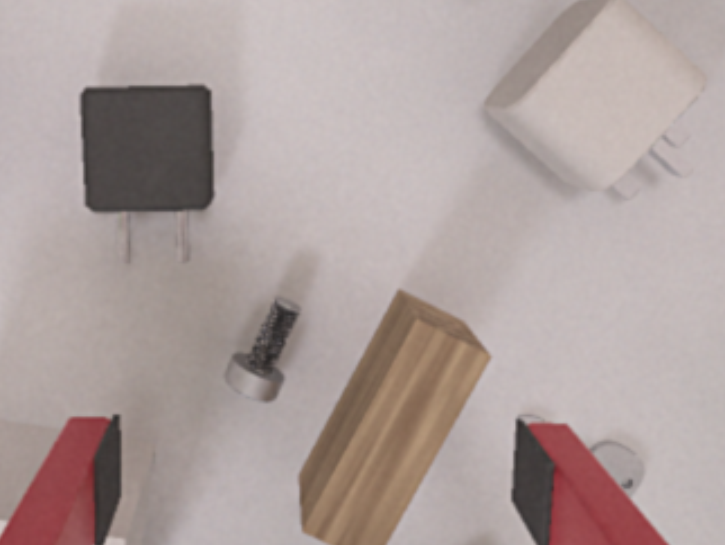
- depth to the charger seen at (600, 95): 9.5 inches.
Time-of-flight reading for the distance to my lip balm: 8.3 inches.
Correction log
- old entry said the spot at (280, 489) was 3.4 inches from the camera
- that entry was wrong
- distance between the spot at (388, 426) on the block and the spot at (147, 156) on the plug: 4.2 inches.
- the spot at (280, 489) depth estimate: 12 inches.
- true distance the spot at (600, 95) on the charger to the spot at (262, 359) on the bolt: 5.1 inches.
